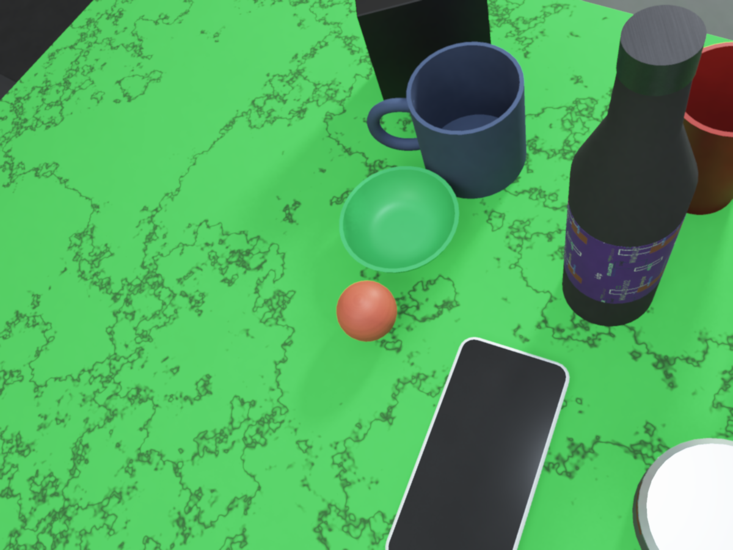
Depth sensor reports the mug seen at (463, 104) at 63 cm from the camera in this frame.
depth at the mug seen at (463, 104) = 63 cm.
